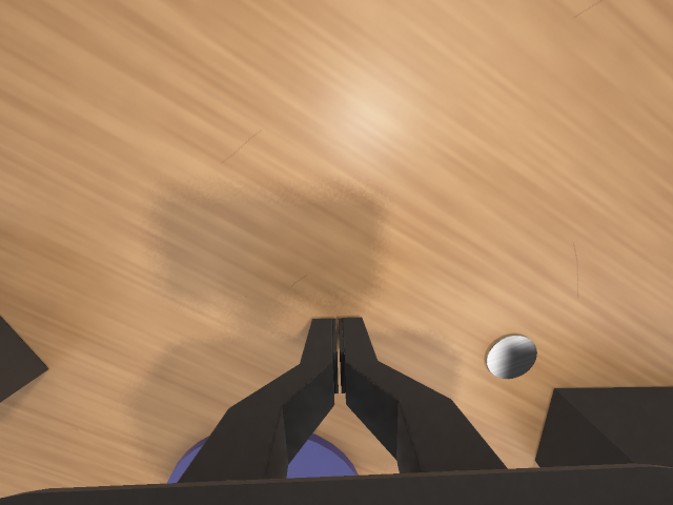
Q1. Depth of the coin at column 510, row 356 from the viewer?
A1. 4.7 inches

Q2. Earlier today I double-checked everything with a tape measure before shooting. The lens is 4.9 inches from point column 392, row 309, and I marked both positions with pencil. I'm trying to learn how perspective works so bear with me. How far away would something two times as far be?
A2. 9.8 inches

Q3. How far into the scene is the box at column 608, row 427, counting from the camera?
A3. 4.6 inches

